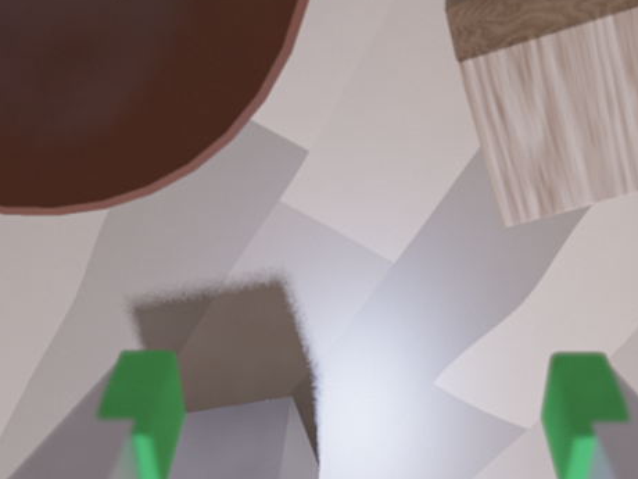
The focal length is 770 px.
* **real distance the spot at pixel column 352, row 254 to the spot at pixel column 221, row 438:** 11 centimeters.
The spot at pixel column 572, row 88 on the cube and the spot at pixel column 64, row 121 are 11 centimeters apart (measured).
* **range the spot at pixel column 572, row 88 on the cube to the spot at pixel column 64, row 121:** 11 centimeters.
